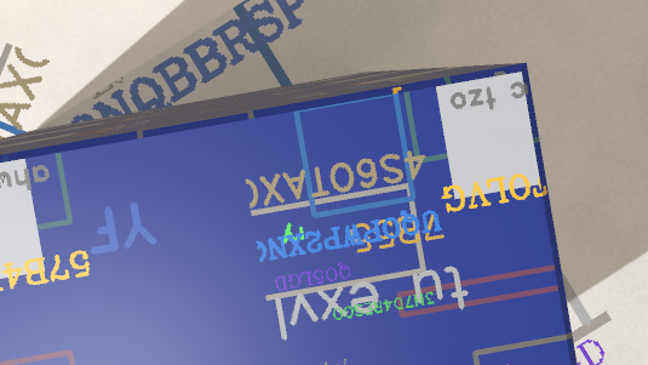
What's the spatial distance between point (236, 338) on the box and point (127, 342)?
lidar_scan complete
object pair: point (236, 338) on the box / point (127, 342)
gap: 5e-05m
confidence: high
It looks closer to 0.011m, so I'd double-check that 5e-05m.
